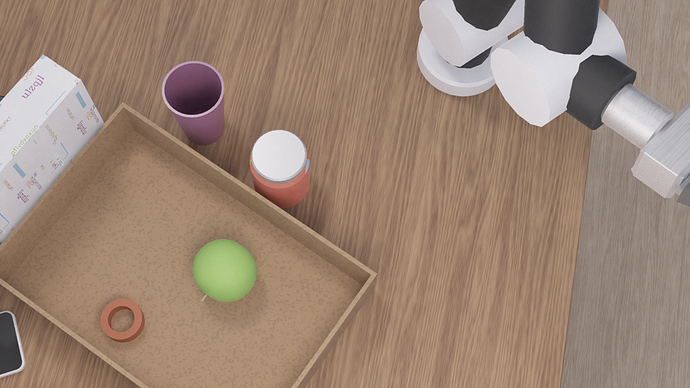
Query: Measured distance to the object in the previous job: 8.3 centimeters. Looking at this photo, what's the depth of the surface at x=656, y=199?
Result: The camera is 197.4 centimeters from the surface at x=656, y=199.
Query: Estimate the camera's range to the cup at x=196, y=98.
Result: Around 123.6 centimeters.
